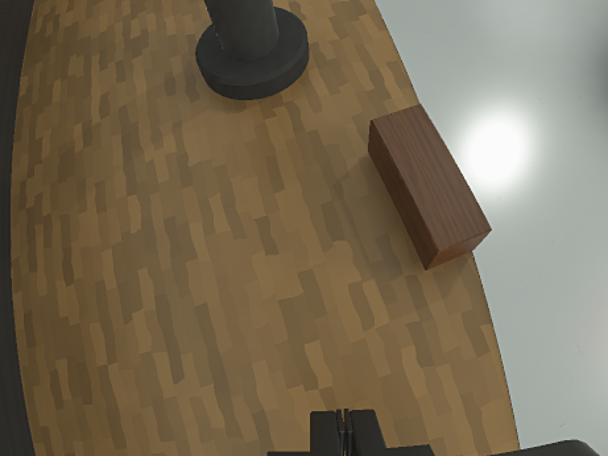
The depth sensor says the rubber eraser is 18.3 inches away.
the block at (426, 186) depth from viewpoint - 9.3 inches
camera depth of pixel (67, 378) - 10 inches
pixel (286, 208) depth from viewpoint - 11.1 inches
